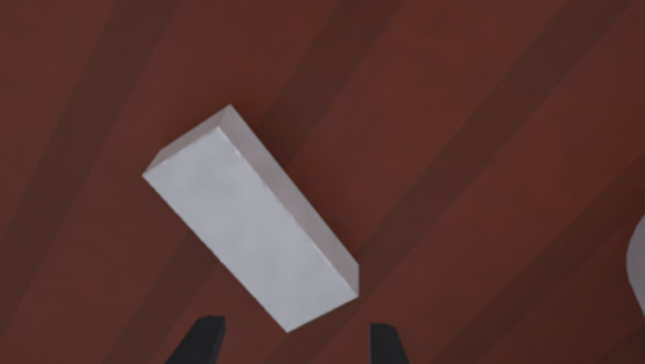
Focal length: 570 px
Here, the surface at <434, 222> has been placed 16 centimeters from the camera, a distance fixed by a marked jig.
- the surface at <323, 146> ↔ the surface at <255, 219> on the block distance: 2.6 centimeters.
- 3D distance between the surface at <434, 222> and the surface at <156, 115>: 8.1 centimeters.
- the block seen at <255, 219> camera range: 14.4 centimeters.
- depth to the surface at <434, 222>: 16 centimeters.
